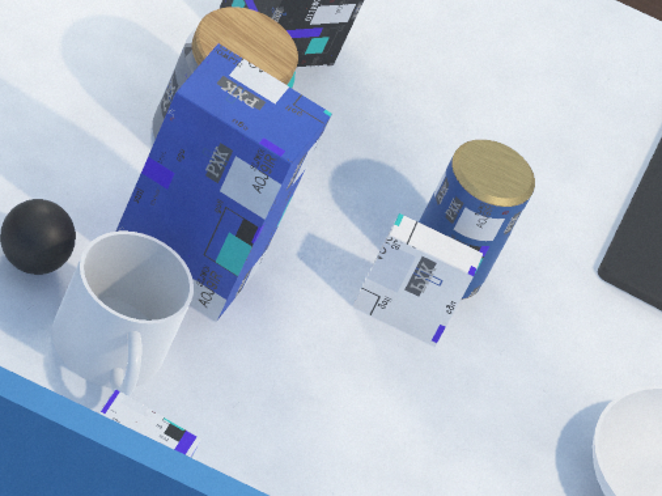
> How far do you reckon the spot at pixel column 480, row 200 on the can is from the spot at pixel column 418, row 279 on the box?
0.08 metres
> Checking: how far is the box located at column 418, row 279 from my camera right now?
2.92 metres
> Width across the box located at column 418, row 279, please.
0.07 metres
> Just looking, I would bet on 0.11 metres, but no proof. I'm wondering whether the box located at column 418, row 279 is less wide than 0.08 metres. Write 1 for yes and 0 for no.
1
